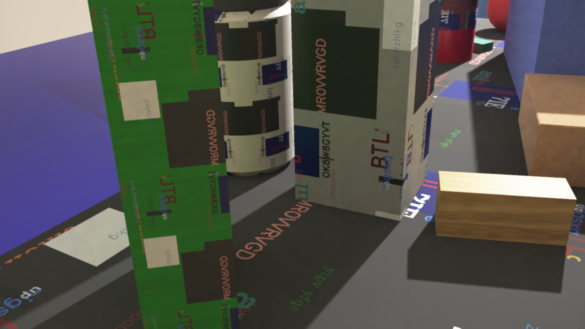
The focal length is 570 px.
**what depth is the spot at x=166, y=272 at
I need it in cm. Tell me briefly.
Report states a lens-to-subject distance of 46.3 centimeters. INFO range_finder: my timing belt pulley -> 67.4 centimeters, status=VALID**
From what you told me, 46.3 centimeters.

